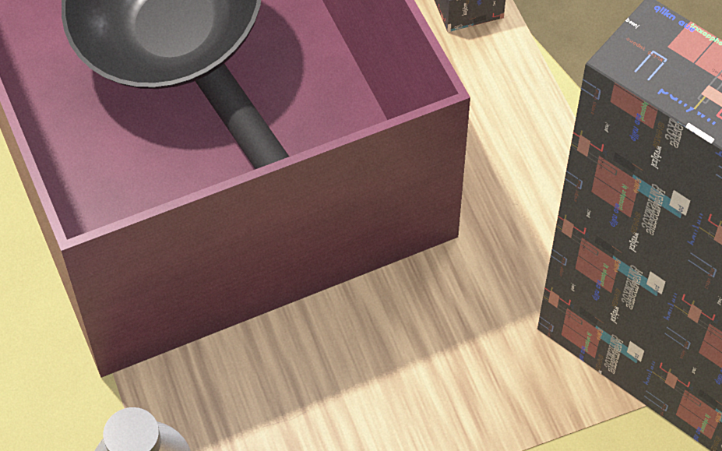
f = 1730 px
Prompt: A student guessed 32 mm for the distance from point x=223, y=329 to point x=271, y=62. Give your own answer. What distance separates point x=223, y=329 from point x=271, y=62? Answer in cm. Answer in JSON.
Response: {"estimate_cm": 21.8}

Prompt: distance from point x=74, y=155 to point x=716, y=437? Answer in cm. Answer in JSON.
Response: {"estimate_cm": 48.2}

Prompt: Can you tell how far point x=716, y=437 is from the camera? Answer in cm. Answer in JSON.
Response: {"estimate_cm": 108.8}

